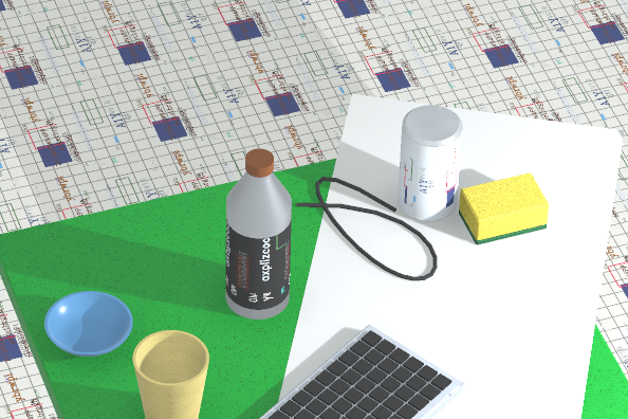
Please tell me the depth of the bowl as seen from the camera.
3.44 metres
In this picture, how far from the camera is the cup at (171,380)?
3.36 metres
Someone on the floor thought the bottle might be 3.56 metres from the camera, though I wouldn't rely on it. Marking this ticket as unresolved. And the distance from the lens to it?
3.38 metres
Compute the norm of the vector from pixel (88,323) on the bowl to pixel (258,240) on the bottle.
0.21 metres
